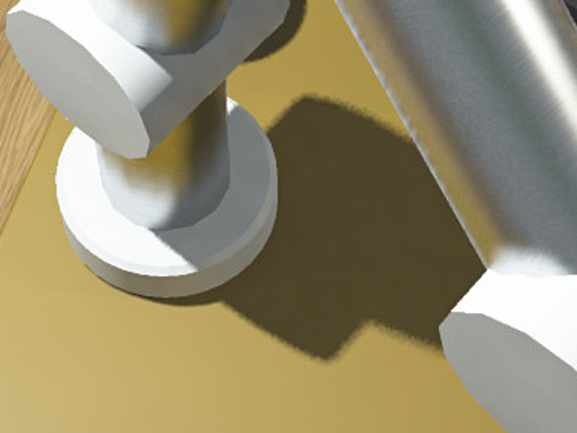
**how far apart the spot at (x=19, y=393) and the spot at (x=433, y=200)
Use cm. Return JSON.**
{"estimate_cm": 25.8}

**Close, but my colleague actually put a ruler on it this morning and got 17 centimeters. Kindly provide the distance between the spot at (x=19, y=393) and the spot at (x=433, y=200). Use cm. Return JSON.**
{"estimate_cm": 17}

